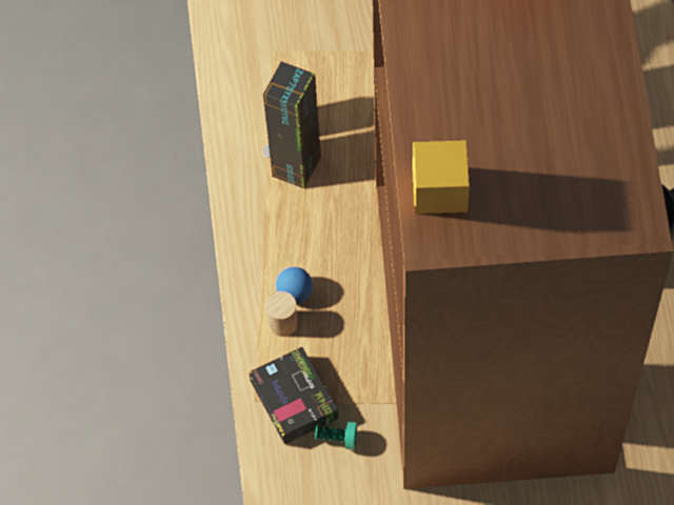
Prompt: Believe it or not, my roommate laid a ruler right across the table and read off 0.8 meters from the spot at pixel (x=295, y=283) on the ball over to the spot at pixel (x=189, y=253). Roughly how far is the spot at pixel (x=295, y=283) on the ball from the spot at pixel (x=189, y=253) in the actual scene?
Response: 0.8 meters

